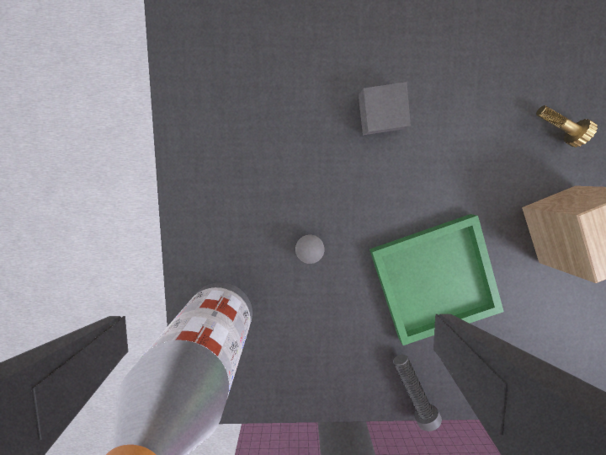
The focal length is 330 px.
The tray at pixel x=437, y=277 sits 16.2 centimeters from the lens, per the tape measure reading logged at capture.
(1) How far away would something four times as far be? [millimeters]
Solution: 648
